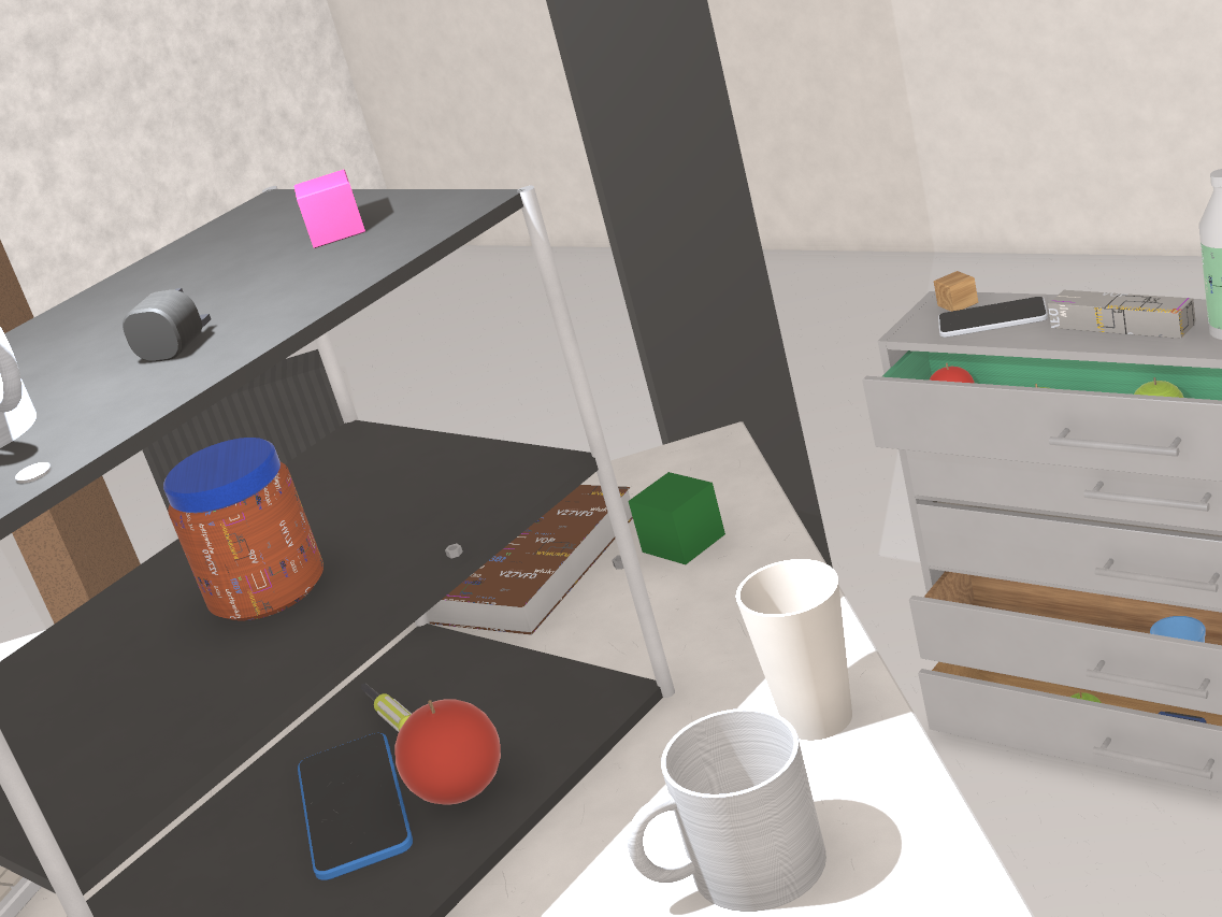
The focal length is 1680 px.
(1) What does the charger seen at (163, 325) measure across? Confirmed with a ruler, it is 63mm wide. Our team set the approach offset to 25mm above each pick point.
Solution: 63mm
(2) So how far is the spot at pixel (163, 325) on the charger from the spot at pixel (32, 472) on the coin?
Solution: 186mm
